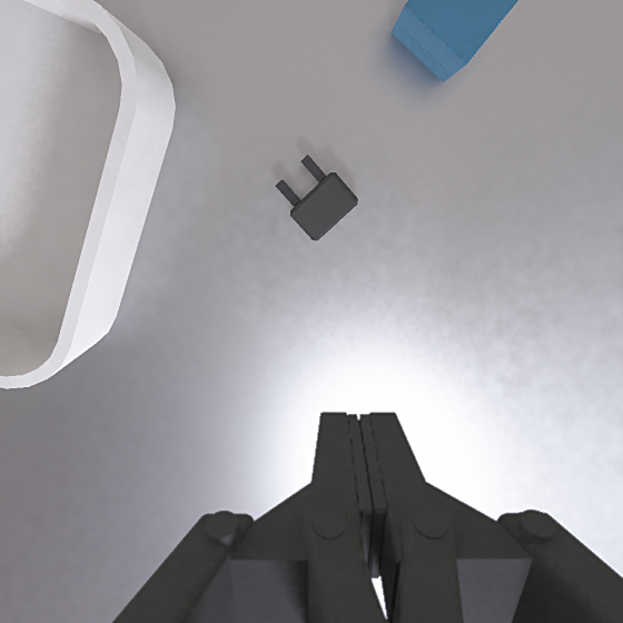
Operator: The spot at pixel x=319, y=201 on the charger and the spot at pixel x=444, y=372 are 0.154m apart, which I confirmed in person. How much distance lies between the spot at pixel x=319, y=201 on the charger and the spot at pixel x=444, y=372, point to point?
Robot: 0.154m.
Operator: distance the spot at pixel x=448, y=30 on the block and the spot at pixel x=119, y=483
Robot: 0.38m.
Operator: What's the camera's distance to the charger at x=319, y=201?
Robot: 0.281m.
